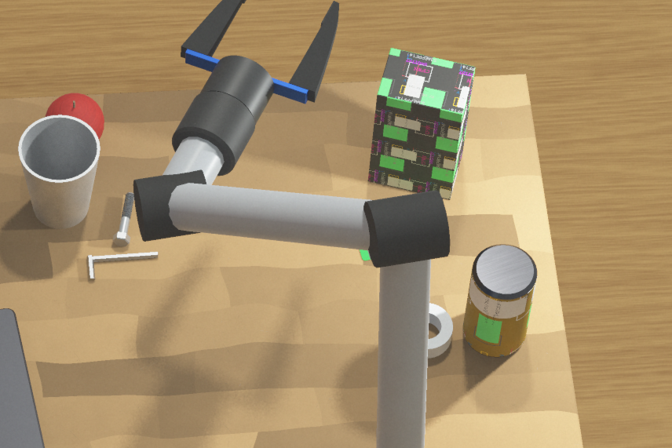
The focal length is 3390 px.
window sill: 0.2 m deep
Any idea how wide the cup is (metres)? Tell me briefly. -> The width of the cup is 0.08 m.
